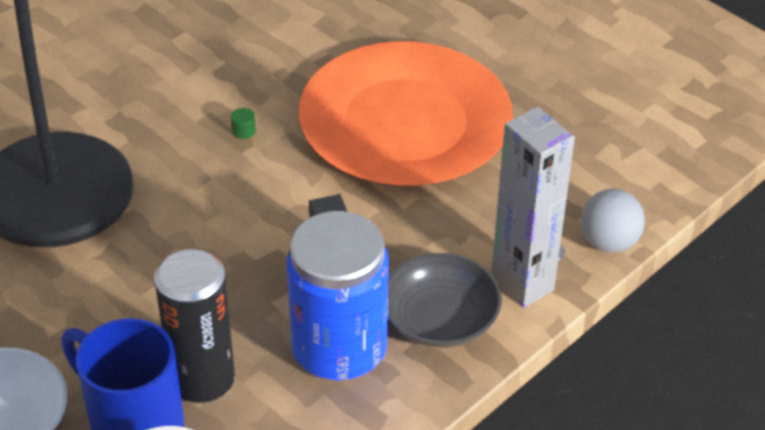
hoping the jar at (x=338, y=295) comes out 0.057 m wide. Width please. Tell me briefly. Looks like 0.077 m.
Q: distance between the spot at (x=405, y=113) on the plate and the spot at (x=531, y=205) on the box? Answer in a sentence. The distance is about 0.287 m.
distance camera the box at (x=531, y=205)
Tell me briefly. Roughly 1.241 m.
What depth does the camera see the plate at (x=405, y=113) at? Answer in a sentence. The camera is 1.489 m from the plate at (x=405, y=113).
